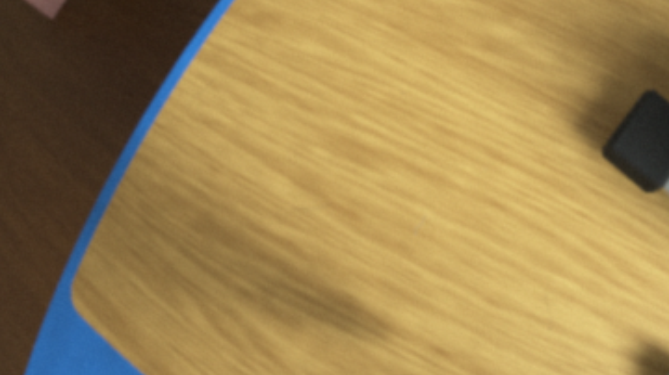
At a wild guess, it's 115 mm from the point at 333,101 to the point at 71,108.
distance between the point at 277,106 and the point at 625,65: 169 mm.
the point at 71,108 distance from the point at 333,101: 1337 mm.
